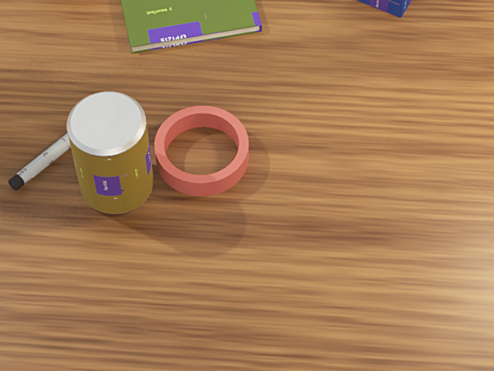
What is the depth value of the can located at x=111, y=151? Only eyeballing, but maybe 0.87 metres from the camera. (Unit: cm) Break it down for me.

Physical span ≈ 7.1 cm
Endpoints: (74, 160), (148, 144)
Apparent span = sqrt((148 - 74)^2 + (160 - 144)^2) = 76 px
Focal length ≈ 1210 px
Distance from the camera = focal length * physical span / apparent span = 1210 * 7.1 / 76 = 113.0 cm
